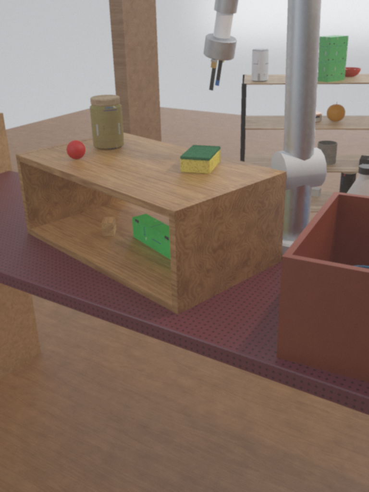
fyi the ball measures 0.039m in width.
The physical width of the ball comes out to 0.039m.
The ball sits 1.161m from the camera.
